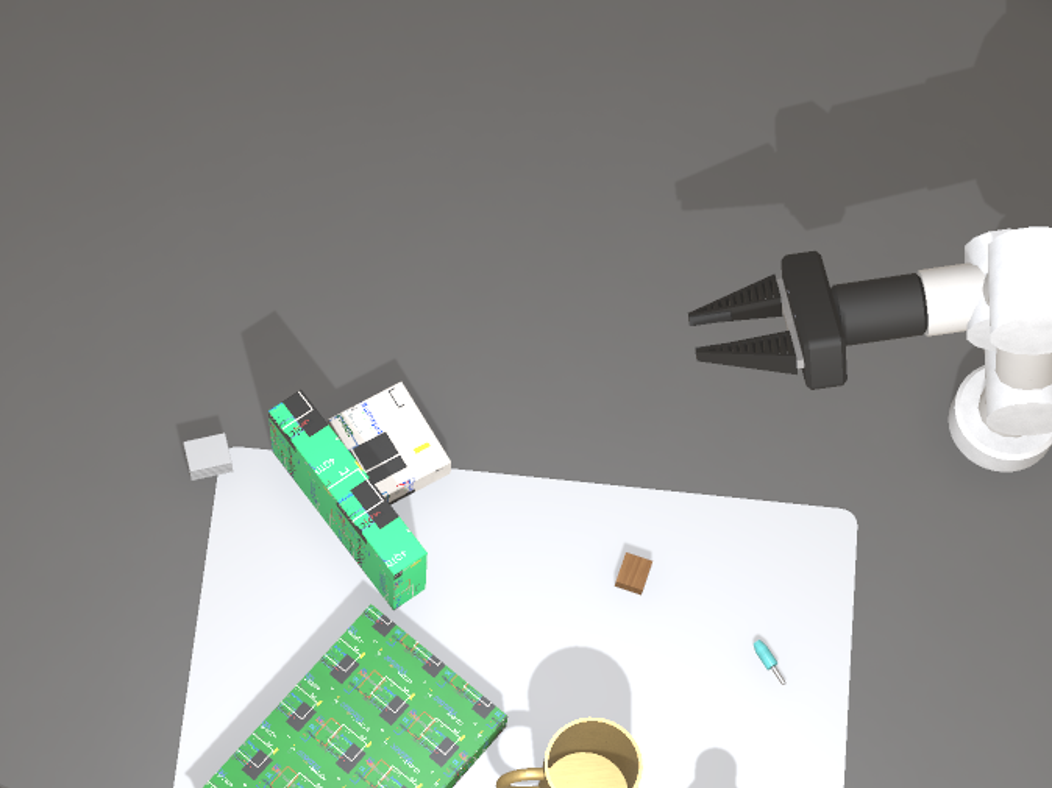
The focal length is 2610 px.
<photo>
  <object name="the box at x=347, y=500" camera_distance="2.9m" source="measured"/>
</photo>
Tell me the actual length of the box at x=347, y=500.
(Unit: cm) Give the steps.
Distance: about 290.0 cm (given)
Edge pixels: (277, 406), (417, 591)
Apparent span = sqrt((417 - 277)^2 + (591 - 406)^2) = 232 px
True span = distance * apparent span / focal length = 290.0 * 232 / 2610 = 25.8 cm
